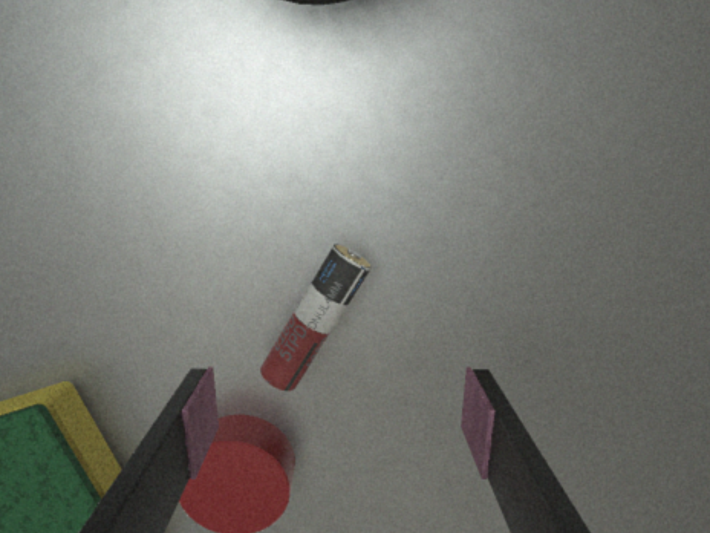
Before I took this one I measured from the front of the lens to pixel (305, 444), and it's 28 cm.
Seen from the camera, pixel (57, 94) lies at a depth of 22 cm.
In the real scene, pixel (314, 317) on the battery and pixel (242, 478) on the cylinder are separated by 11 cm, point to point.
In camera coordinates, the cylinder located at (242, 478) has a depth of 25 cm.
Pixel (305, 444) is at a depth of 28 cm.
